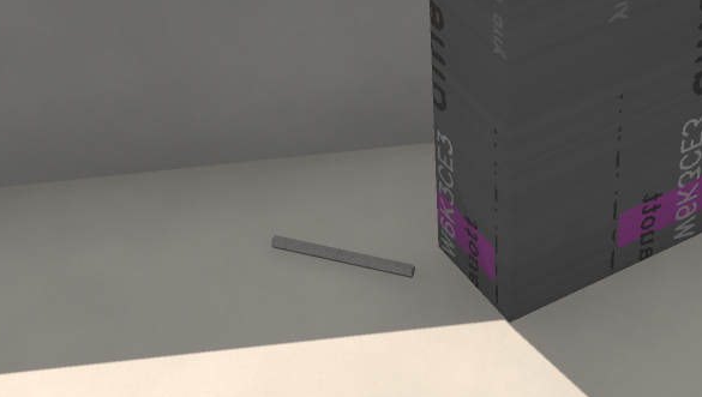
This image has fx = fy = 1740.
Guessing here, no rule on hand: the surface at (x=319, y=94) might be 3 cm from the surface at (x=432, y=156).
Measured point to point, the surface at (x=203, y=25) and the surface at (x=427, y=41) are 7 cm apart.
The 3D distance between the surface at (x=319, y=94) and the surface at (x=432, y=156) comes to 4 cm.
